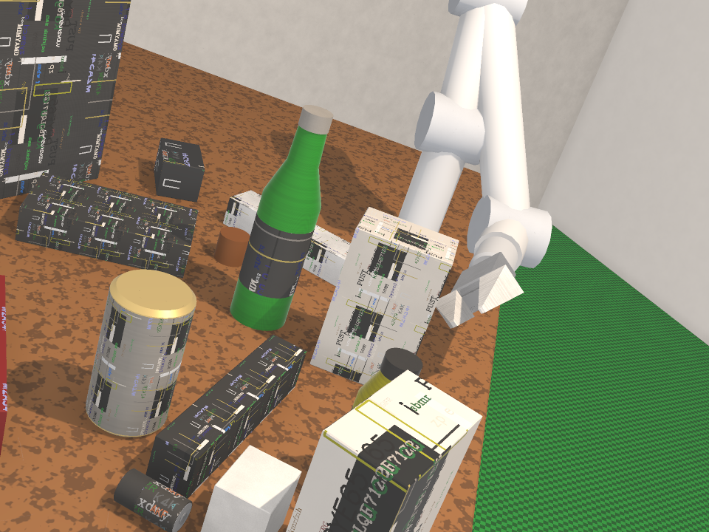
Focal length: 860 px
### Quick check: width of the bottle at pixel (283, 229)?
I'd estimate 5.8 cm.

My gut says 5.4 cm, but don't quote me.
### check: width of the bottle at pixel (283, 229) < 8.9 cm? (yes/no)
Yes.

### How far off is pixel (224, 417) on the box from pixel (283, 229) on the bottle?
Just about 22.2 cm.

